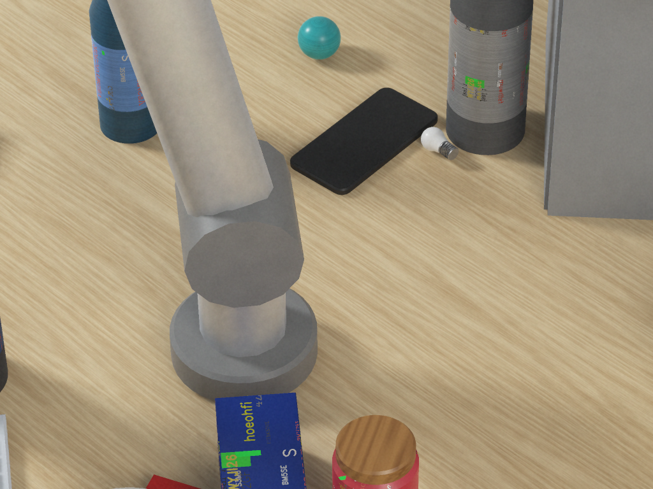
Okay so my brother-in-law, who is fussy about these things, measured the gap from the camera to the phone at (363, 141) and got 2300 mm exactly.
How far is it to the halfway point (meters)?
1.15
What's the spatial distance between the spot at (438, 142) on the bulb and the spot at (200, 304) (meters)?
0.35
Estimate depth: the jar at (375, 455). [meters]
1.83
